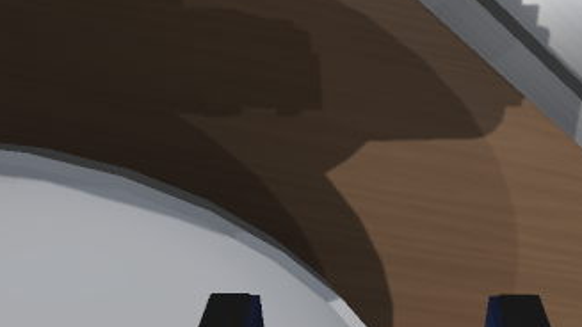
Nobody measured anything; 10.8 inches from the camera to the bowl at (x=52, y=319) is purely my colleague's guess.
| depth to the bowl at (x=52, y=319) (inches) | 7.8 |
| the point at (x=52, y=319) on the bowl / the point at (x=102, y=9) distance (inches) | 3.8 |
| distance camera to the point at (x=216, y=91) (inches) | 6.3 |
